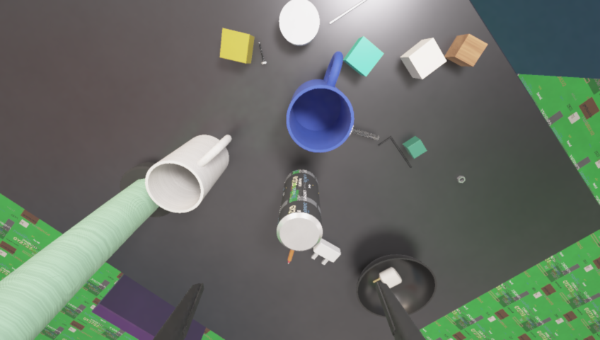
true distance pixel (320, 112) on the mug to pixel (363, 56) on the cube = 3.6 inches
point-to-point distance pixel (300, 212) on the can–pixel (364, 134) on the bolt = 6.2 inches
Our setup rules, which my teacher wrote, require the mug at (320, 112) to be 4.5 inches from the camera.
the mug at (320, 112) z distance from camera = 14.8 inches
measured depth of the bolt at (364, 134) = 14.9 inches
